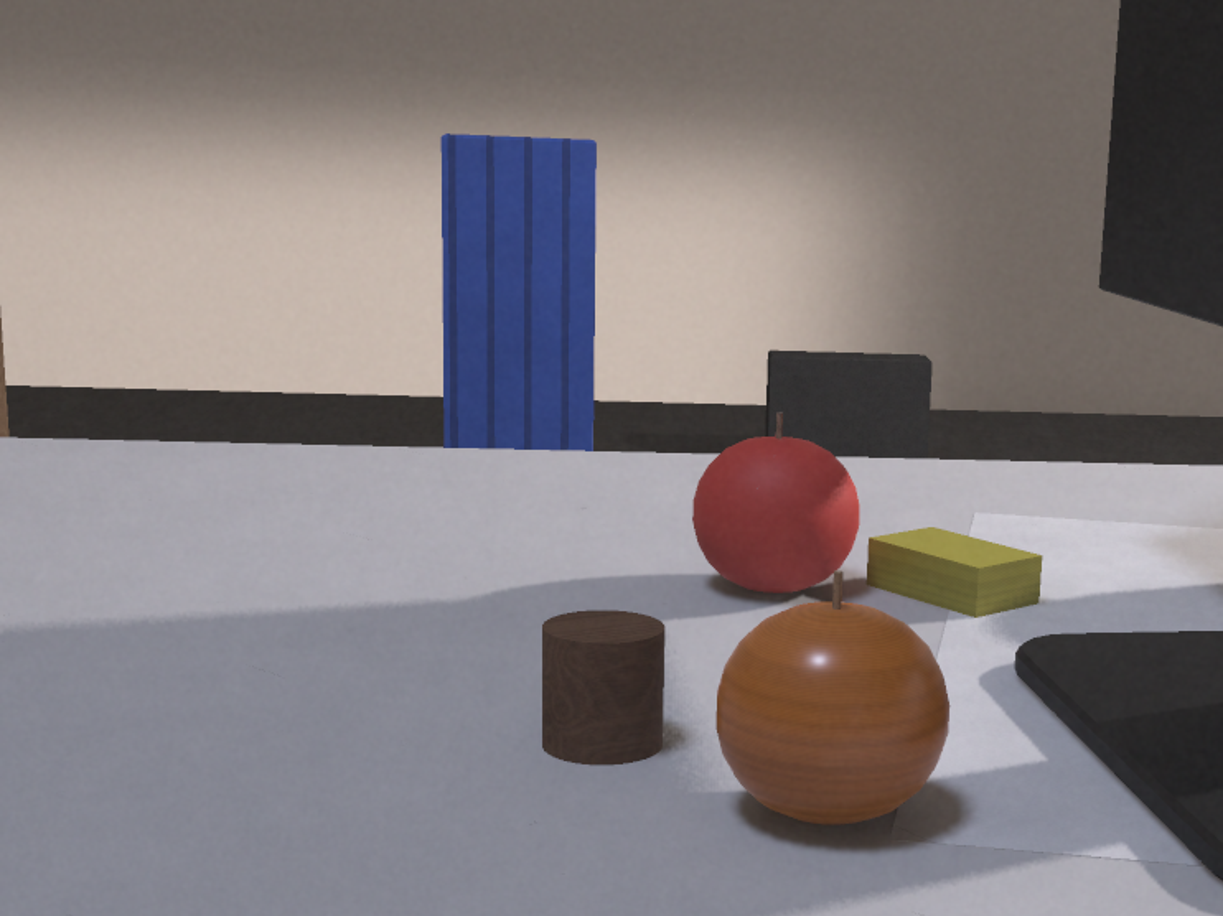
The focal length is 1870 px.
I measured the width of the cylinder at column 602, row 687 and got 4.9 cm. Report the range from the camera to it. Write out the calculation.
True size = 4.9 cm (from the question)
Endpoints: (543, 687), (663, 687)
Size in the image = 663 - 543 = 120 px
Depth = focal length × true size / size in the image = 1870 × 4.9 / 120 = 76.4 cm
